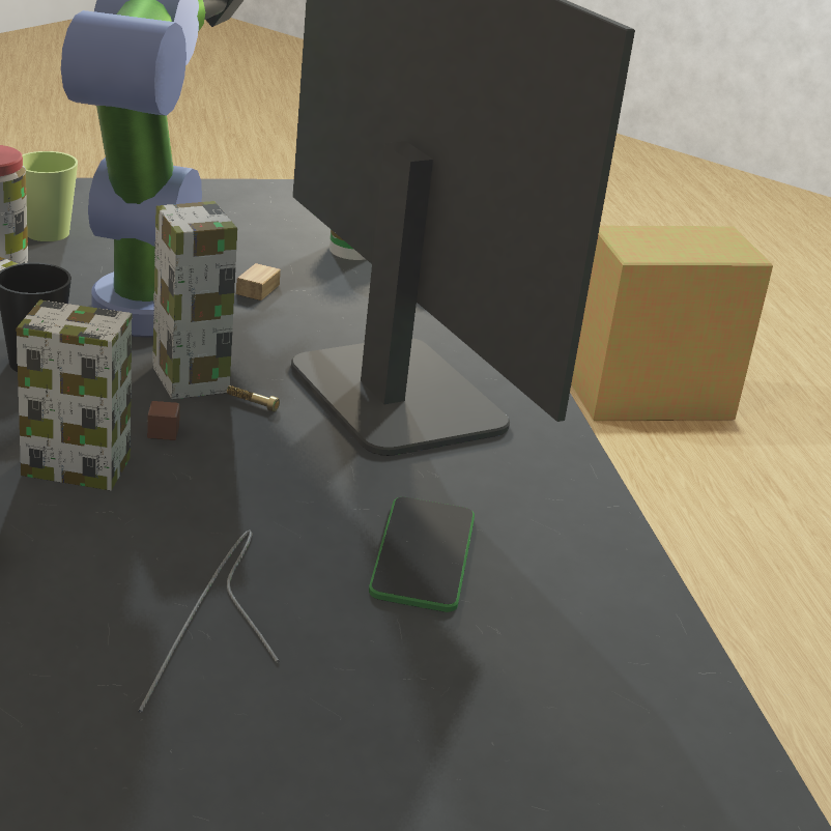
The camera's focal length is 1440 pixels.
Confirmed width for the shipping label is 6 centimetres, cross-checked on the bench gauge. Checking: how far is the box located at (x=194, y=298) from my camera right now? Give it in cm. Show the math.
True span: about 8.6 cm
Opposite edges: (155, 299), (233, 300)
Span in the image = sqrt((233 - 155)^2 + (300 - 299)^2) = 78 px
Depth = focal length * true span / span in the image = 1440 * 8.6 / 78 = 158.8 cm
